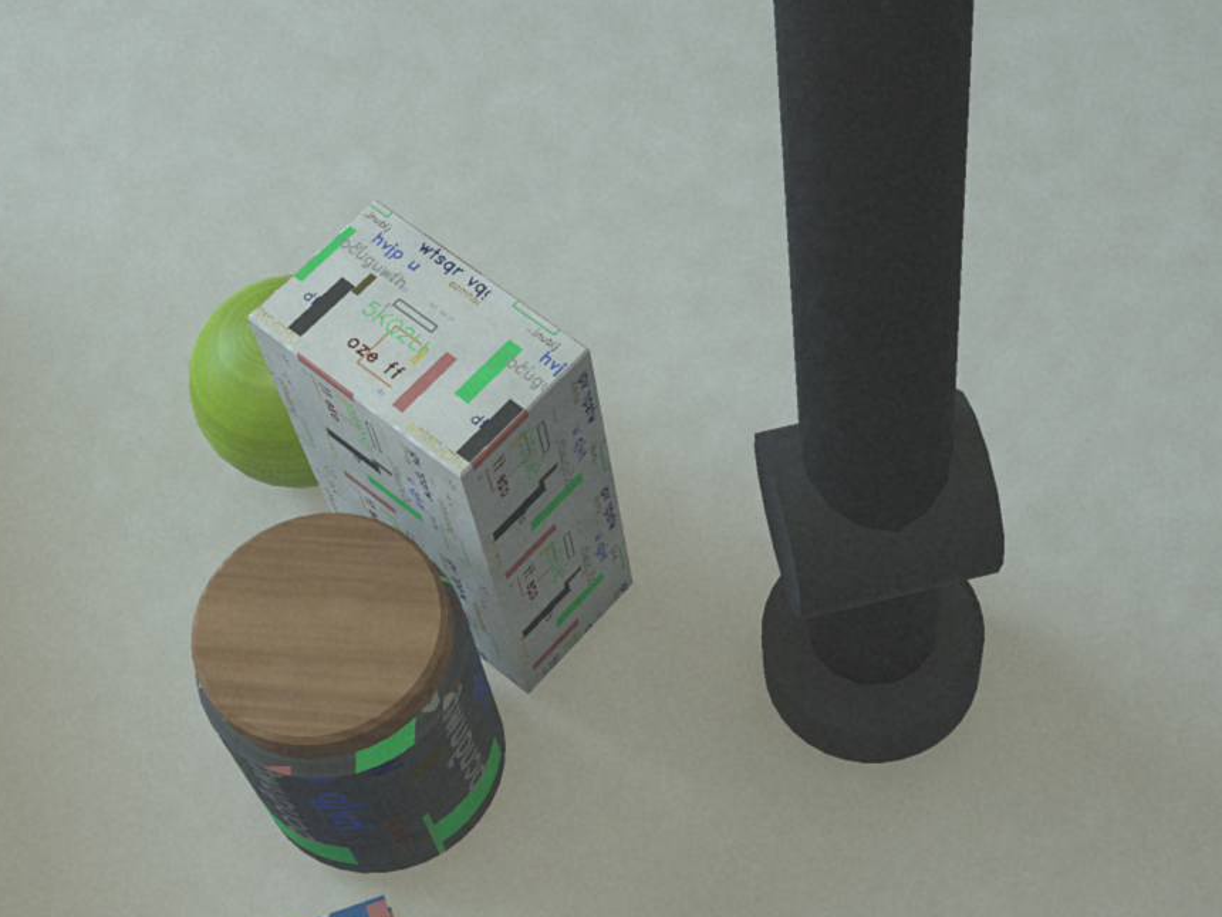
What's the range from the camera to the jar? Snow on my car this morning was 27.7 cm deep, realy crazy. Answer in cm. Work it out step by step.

Actual span ~ 8.3 cm
Edge pixels: (231, 753), (471, 633)
Apparent span = sqrt((471 - 231)**2 + (753 - 633)**2) = 268 px
Focal length ~ 2150 px
Distance = focal length * actual span / apparent span = 2150 * 8.3 / 268 = 66.6 cm
